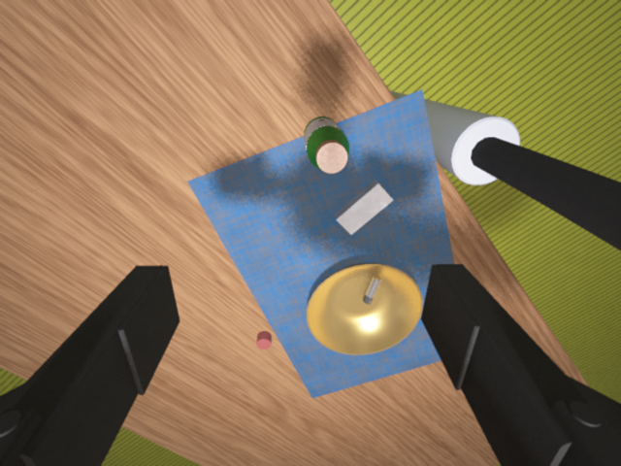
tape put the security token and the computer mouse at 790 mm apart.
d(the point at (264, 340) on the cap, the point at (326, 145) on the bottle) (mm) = 378
